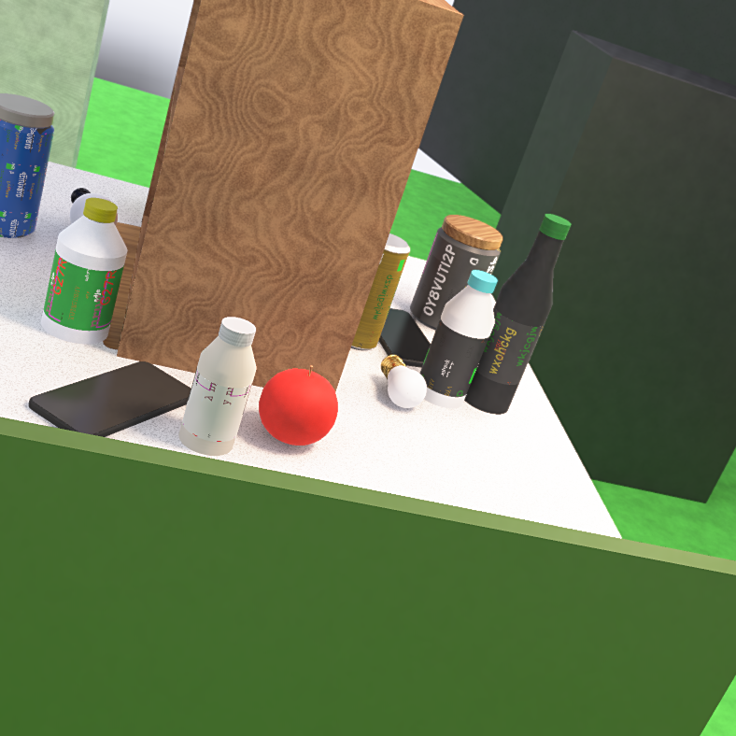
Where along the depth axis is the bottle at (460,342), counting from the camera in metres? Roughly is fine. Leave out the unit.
1.15
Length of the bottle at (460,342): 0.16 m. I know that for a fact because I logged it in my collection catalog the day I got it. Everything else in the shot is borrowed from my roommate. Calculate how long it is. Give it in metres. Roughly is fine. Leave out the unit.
0.16
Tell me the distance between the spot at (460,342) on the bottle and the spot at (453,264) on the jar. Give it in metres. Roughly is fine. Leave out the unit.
0.22
